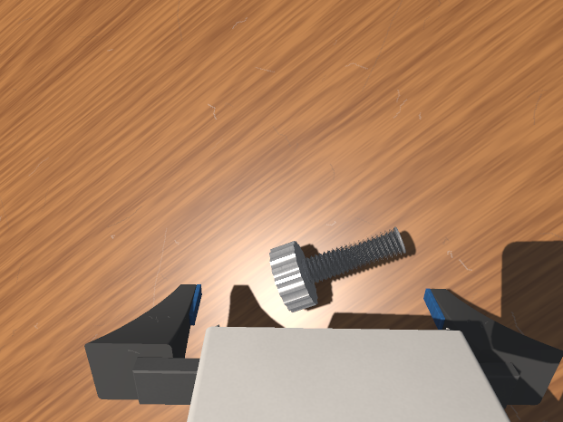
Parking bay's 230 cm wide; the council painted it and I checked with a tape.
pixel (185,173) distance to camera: 22 cm.
